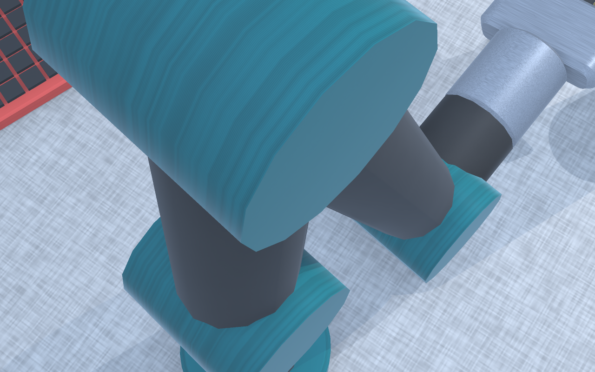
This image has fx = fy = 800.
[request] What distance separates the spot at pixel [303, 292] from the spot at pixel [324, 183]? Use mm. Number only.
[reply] 149
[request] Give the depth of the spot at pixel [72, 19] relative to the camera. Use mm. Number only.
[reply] 203
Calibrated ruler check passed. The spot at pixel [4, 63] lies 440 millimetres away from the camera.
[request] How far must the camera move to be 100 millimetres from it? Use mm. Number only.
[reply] 340
